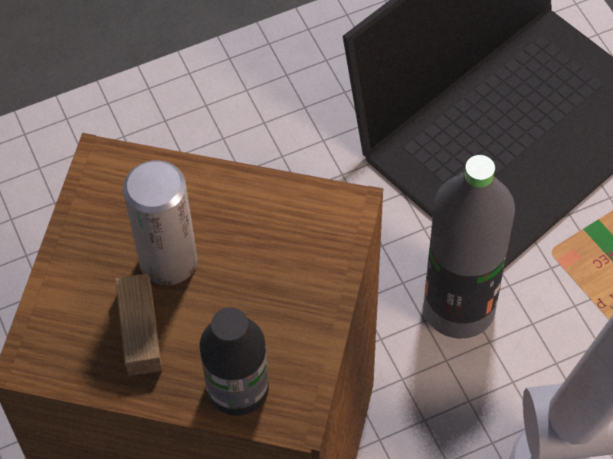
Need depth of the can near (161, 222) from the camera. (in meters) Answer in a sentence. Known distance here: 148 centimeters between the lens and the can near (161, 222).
The depth is 1.48 m.
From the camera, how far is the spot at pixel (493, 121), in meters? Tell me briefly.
Depth: 2.28 m.
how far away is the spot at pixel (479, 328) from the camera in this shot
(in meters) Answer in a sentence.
It's 2.1 m away.
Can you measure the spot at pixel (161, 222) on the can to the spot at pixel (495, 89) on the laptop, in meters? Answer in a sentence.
I get 0.96 m.
